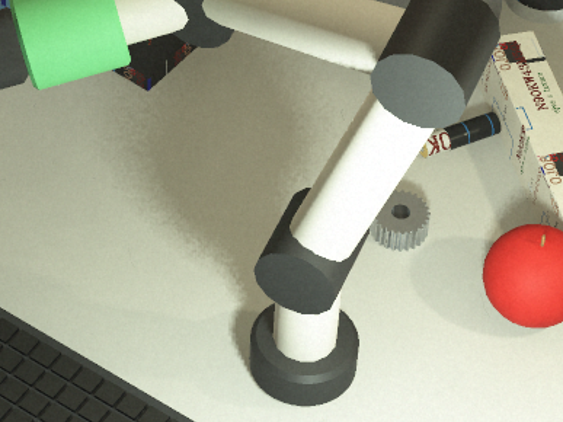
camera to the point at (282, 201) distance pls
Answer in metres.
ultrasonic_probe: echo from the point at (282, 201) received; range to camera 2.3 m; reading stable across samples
2.3 m from the camera.

